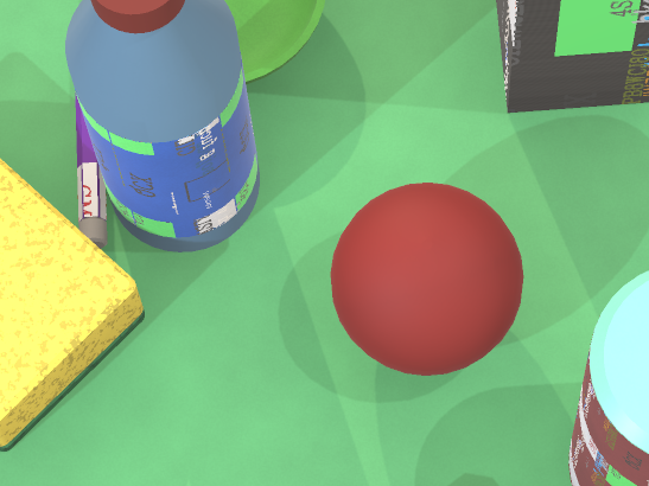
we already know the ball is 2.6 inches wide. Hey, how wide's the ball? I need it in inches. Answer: 2.6 inches
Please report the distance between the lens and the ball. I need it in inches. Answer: around 32.5 inches
